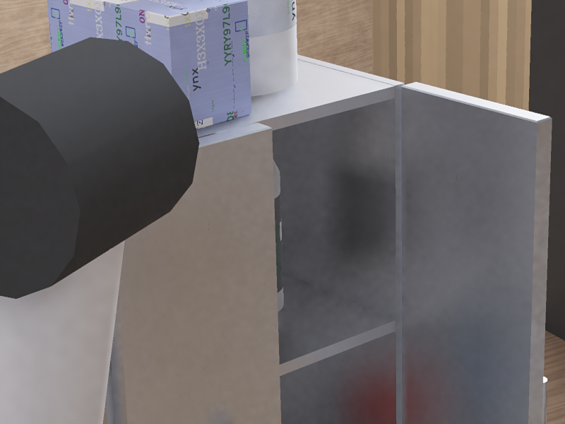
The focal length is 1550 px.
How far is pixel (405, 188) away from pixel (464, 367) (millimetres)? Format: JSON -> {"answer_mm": 130}
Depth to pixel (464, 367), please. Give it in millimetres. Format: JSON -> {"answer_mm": 1067}
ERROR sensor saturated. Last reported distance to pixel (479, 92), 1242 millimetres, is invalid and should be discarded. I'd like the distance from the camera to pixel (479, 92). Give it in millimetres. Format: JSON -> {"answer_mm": 4629}
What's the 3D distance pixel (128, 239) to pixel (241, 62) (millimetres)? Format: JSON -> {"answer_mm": 142}
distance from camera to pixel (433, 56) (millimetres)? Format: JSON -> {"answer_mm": 4707}
